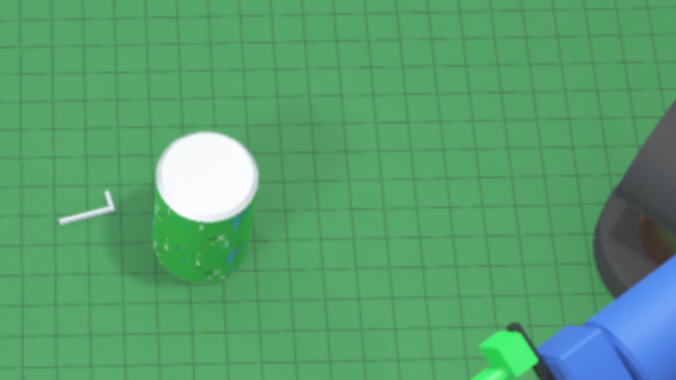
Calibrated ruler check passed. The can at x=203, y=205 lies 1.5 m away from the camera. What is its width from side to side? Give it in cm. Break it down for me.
Distance = 150.0 cm (as stated)
Edges: (155, 204), (252, 210)
Span in pixels = sqrt((252 - 155)**2 + (210 - 204)**2) = 97 px
Focal length ~ 2090 px
Physical span = distance * span in pixels / focal length = 150.0 * 97 / 2090 = 7.0 cm
